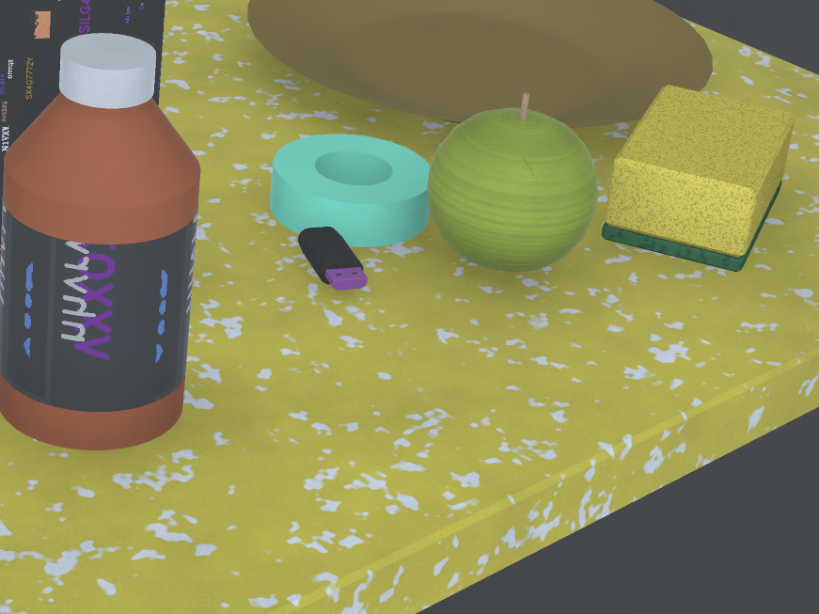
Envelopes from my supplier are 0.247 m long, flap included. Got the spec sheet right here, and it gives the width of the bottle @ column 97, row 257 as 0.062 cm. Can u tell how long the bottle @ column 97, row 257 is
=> About 0.137 m
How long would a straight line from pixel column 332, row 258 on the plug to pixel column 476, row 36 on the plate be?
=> About 0.266 m
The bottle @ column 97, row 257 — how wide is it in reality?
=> It looks closer to 0.062 m, so I'd double-check that 0.062 cm.
